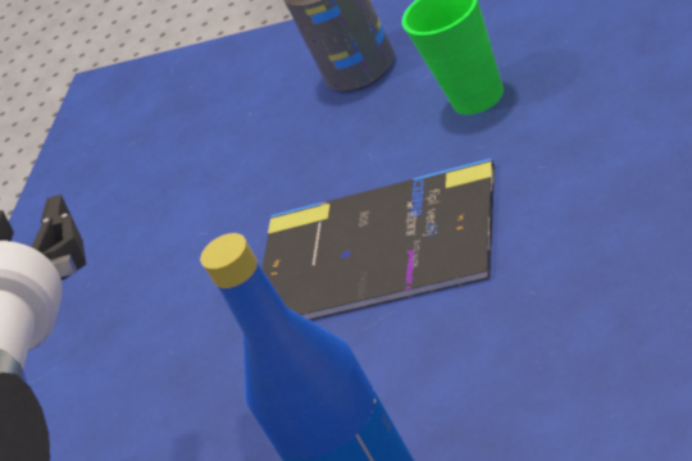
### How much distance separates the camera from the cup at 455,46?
~1495 millimetres.

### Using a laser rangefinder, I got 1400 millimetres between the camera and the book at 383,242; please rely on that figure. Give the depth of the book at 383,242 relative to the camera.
1400 millimetres.

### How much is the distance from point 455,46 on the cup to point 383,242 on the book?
~182 millimetres.

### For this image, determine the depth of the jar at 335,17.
~1543 millimetres.

